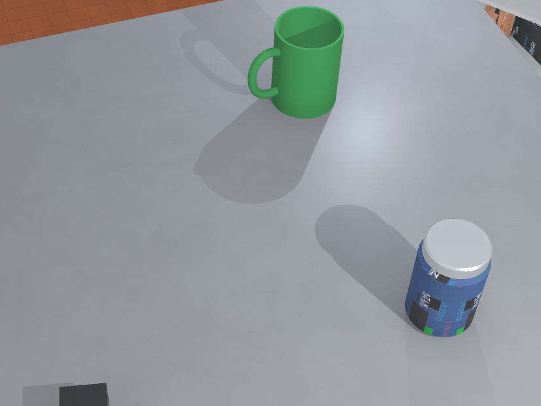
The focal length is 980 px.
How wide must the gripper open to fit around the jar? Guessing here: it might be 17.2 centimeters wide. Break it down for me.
Depth ≈ 87.8 cm
Edges: (414, 266), (483, 289)
Span in pixels = √((483 - 414)² + (289 - 266)²) = 73 px
Physical span = depth × span in pixels / focal length = 87.8 × 73 / 980 = 6.5 cm
